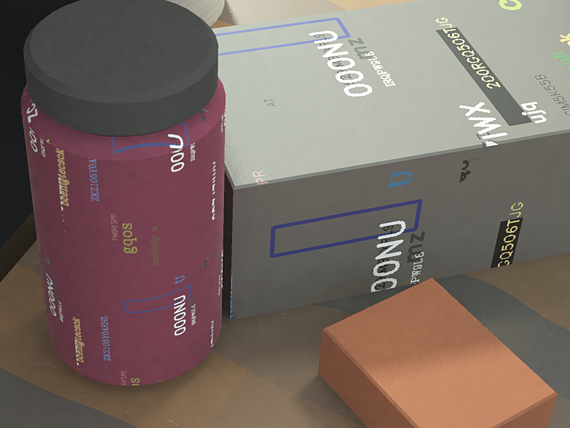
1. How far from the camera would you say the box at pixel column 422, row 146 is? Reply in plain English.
Relative to the camera, the box at pixel column 422, row 146 sits at a depth of 41 cm.
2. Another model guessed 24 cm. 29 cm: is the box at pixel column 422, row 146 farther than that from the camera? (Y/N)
Y.
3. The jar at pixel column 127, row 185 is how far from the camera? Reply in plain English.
Measured from the camera, the jar at pixel column 127, row 185 is 34 cm away.
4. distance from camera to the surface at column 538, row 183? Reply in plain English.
The camera sees the surface at column 538, row 183 at a depth of 43 cm.
